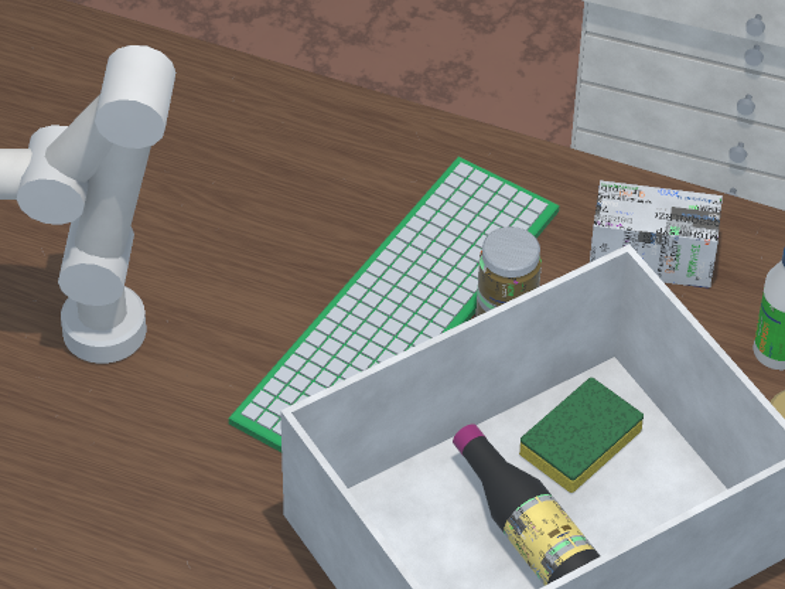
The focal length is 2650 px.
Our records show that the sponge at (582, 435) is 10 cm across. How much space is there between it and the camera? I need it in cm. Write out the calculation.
Actual span ≈ 10.0 cm (your figure)
Edge pixels: (557, 406), (606, 461)
Span in the image = √((606 - 557)² + (461 - 406)²) = 74 px
Depth = focal length · actual span / span in the image = 2650 · 10.0 / 74 = 358.1 cm
